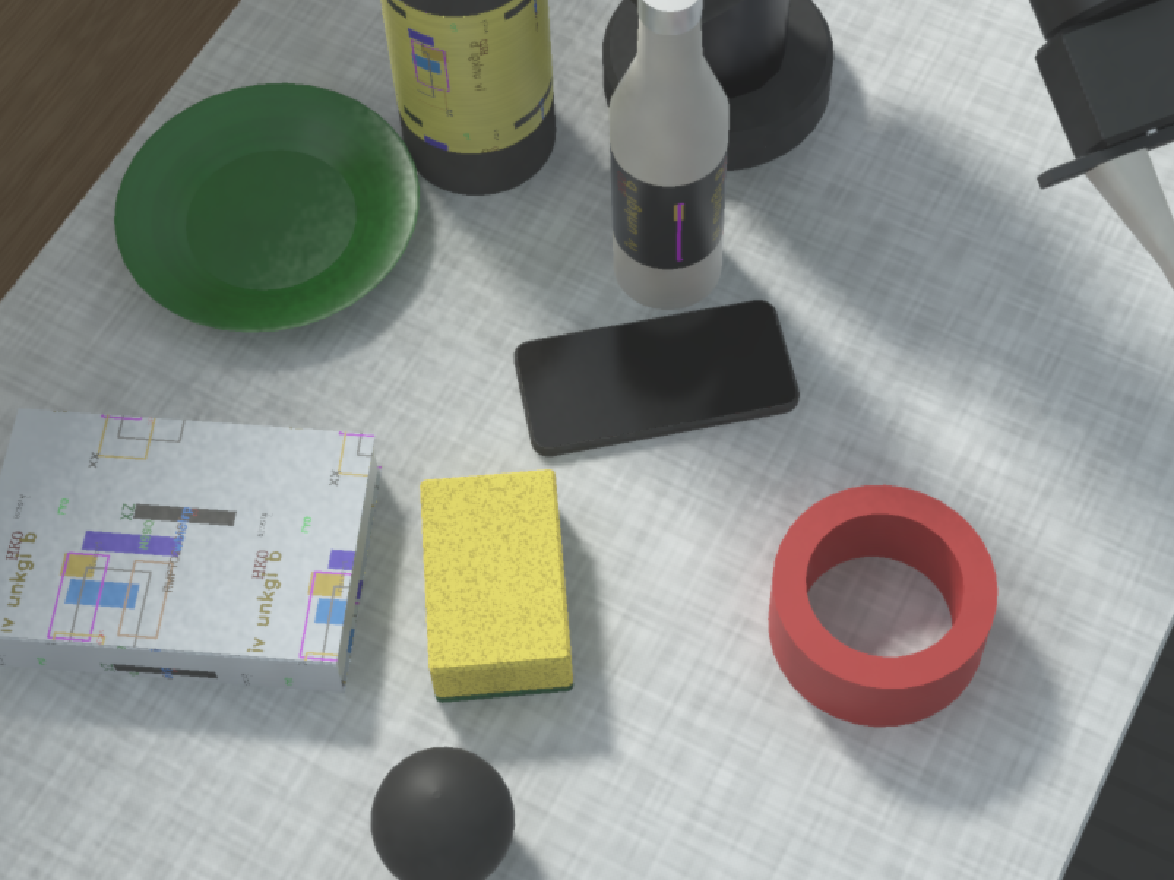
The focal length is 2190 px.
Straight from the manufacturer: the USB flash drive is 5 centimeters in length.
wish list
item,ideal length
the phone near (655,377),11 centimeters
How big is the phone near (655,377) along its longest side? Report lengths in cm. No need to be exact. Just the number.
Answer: 14
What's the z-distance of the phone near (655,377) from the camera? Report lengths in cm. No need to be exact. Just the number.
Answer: 116
